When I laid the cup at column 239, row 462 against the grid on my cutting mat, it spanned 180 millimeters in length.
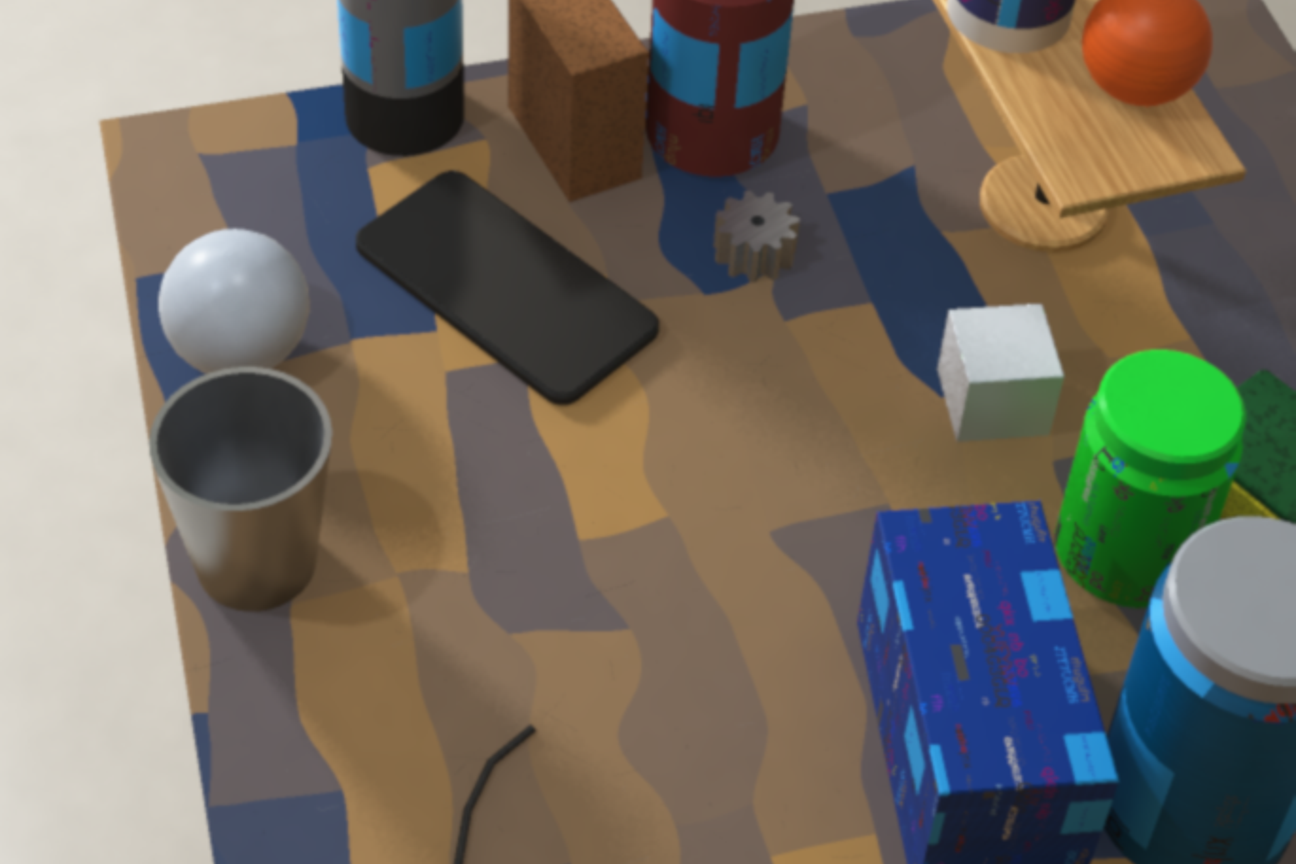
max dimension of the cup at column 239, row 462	180 millimeters
